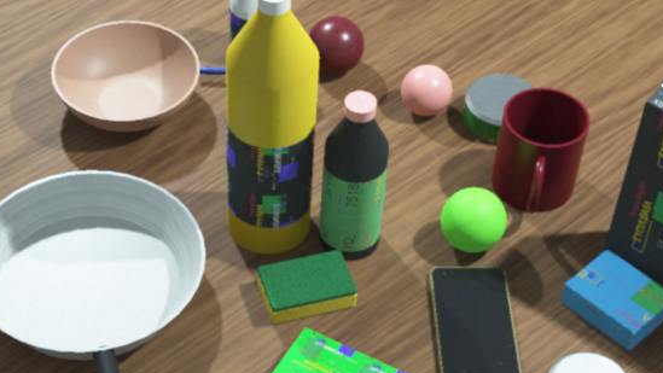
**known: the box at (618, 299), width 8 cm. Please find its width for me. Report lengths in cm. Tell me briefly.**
8 cm

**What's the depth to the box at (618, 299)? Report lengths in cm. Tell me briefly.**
That's 129 cm.

